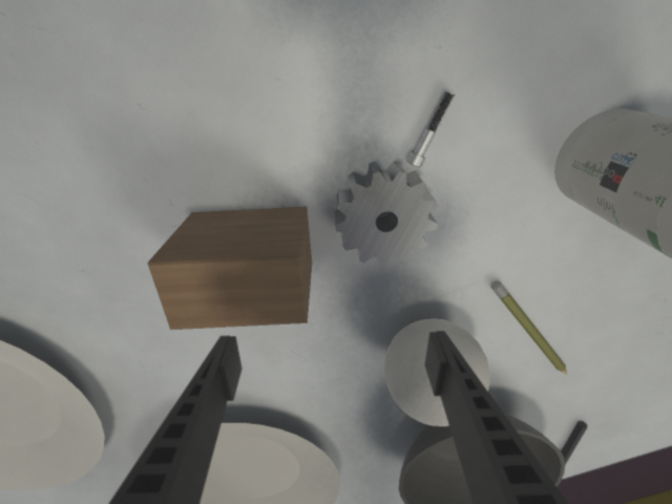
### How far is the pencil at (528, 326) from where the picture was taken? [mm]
approx. 254 millimetres

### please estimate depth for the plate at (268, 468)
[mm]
approx. 335 millimetres

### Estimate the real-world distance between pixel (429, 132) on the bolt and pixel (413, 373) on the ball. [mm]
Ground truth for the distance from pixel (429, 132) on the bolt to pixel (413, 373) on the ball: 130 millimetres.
130 millimetres

